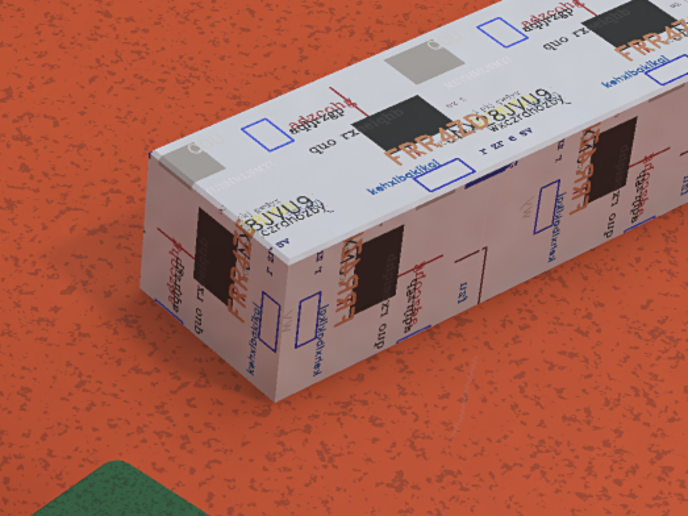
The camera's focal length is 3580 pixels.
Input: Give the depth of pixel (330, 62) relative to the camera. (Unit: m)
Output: 0.808
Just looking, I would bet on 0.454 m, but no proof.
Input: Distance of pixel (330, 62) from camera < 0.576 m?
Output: No
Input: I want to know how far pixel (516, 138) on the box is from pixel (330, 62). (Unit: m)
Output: 0.09
